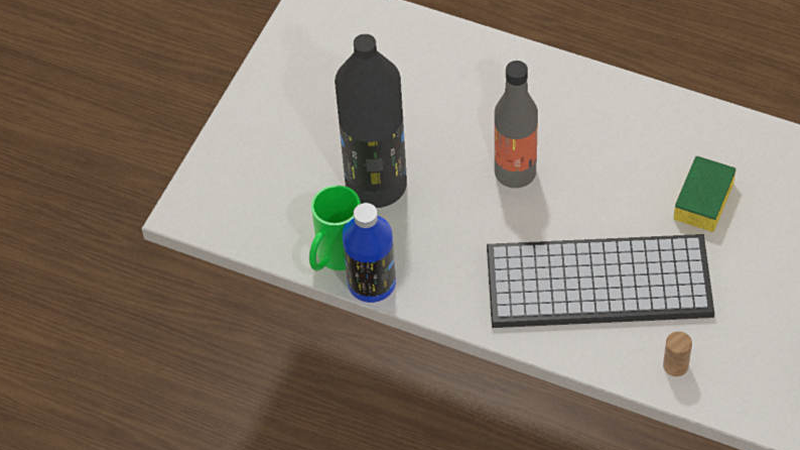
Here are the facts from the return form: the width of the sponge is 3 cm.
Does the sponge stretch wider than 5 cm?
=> No
